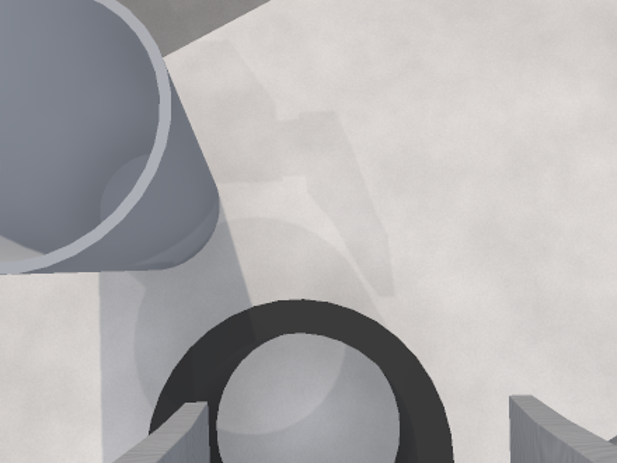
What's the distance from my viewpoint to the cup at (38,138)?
Somewhere near 182 mm.
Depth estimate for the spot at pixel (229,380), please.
I'd say 210 mm.
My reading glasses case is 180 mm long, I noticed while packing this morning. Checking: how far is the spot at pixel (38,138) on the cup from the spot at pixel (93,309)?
They're about 78 mm apart.
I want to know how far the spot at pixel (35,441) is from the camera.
Roughly 211 mm from the viewpoint.
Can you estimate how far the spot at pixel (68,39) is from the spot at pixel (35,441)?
roughly 163 mm
